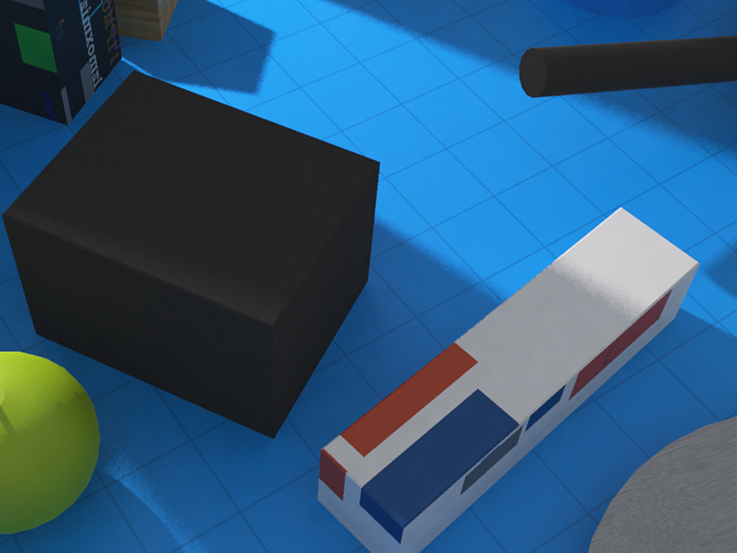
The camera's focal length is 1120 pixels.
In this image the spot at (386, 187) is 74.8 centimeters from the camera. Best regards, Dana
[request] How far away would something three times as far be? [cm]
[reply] 224.4 centimeters.
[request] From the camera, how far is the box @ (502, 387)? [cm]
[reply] 58.8 centimeters.
